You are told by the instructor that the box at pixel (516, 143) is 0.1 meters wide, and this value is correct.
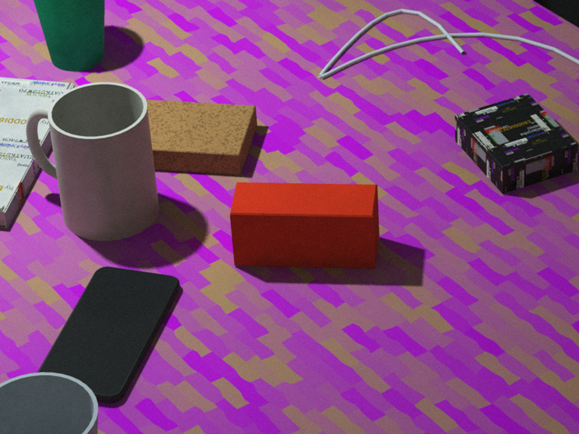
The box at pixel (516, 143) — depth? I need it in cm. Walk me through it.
Physical span ≈ 10.0 cm (your figure)
Edge pixels: (470, 157), (561, 128)
Apparent span = √((561 - 470)² + (157 - 128)²) = 96 px
Focal length ≈ 2160 px
Distance from the camera = focal length × physical span / apparent span = 2160 × 10.0 / 96 = 225.0 cm
